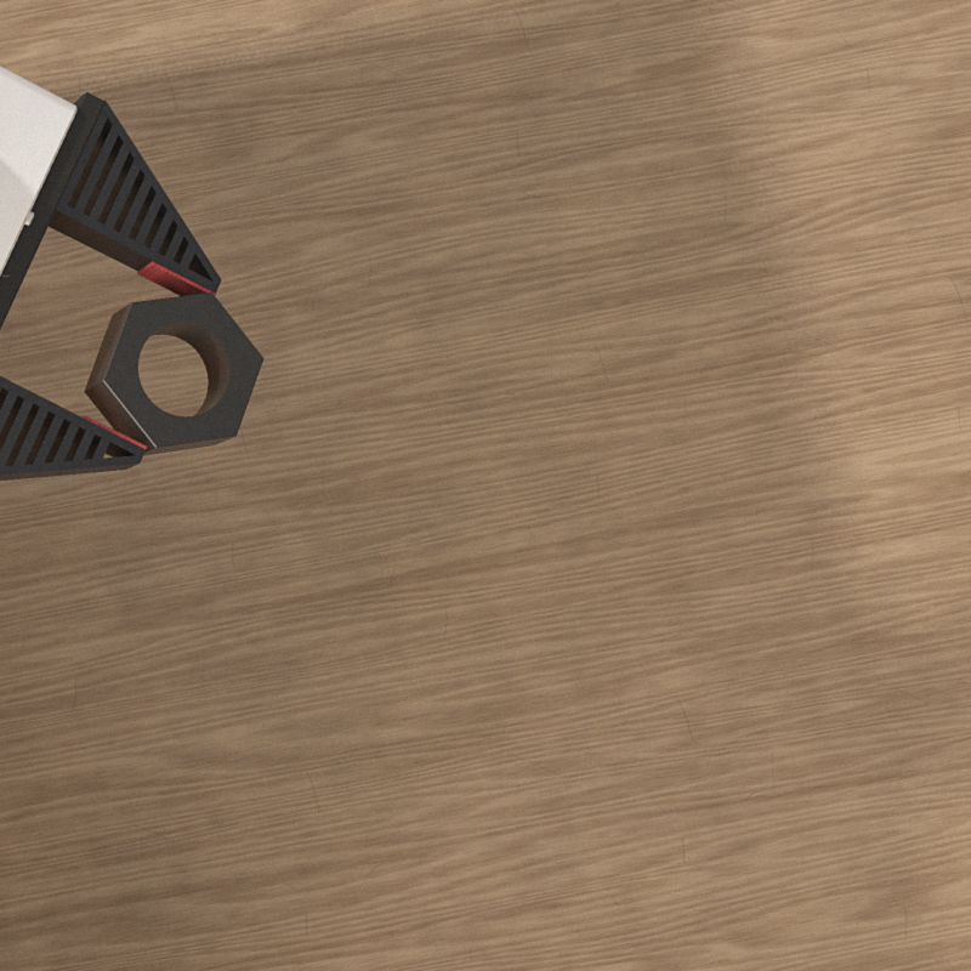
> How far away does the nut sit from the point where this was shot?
76.2 centimetres
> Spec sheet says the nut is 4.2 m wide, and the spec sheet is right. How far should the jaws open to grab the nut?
I think there's been a mix-up: it looks like 4.2 centimetres, not 4.2 m.
